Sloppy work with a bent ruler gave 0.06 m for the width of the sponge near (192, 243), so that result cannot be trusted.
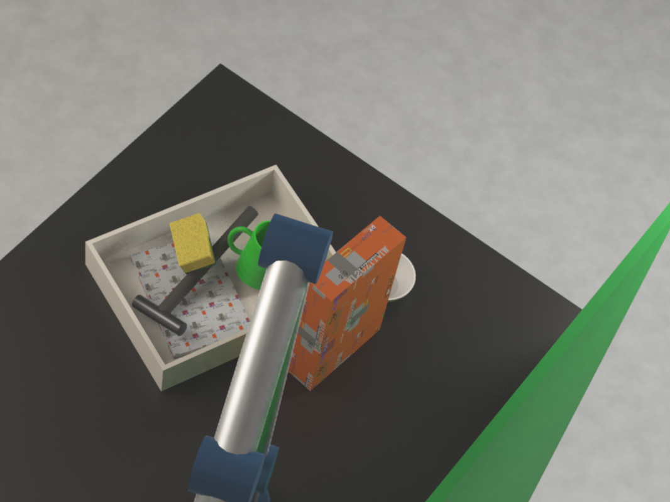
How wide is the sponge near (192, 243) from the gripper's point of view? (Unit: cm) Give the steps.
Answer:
Distance ≈ 302.2 cm
Opposite edges: (174, 248), (210, 239)
Size in the image = √((210 - 174)² + (248 - 239)²) = 37 px
Focal length ≈ 1670 px
Real size = distance × size in the image / focal length = 302.2 × 37 / 1670 = 6.7 cm
